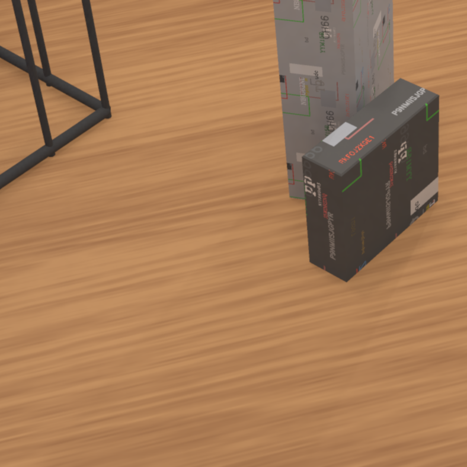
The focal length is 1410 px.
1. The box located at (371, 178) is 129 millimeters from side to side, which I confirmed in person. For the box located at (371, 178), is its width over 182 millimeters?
Nope
